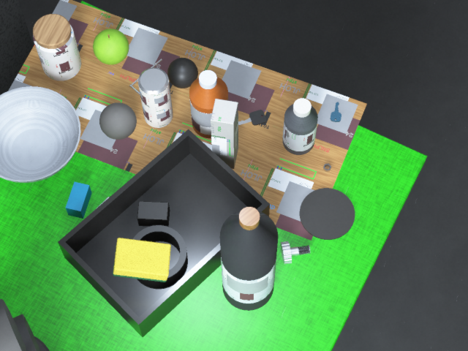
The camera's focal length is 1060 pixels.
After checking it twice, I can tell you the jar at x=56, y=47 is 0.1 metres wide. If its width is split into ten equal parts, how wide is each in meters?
0.01
